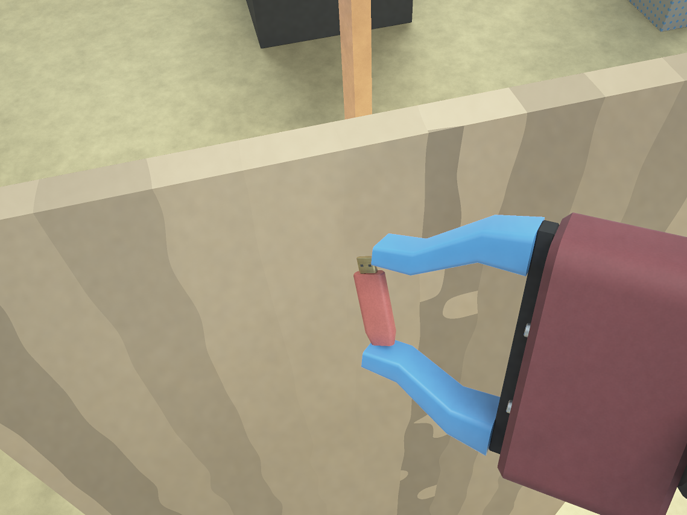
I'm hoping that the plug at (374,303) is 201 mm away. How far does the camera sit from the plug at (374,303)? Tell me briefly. It's roughly 256 mm from the lens.
